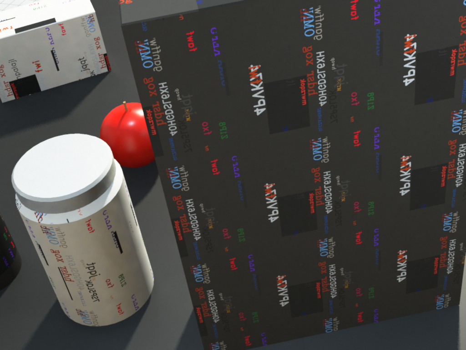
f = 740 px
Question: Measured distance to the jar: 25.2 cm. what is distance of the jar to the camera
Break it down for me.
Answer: Distance from the camera = 25.2 cm (from the question)
Answer: 25.2 cm
